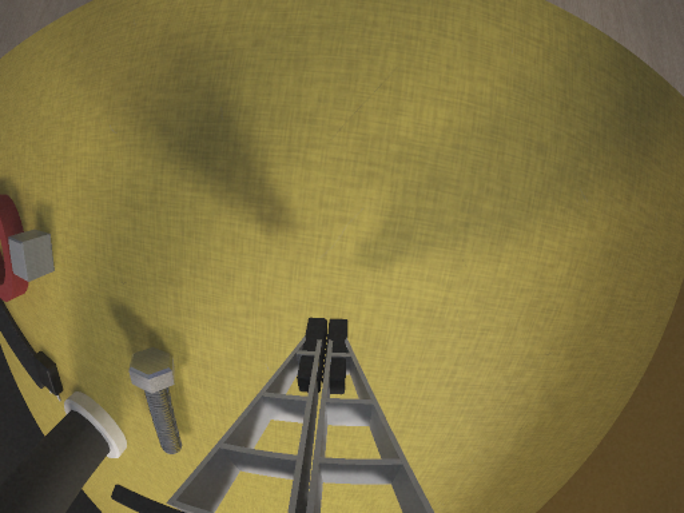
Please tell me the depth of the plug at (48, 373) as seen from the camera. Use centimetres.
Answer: 19.5
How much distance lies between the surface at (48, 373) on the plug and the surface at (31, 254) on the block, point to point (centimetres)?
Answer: 16.1
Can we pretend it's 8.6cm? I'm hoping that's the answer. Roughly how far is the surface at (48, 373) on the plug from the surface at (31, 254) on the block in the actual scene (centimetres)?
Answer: 16.1
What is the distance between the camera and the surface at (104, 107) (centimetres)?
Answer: 13.7
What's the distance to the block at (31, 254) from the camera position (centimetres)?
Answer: 14.4
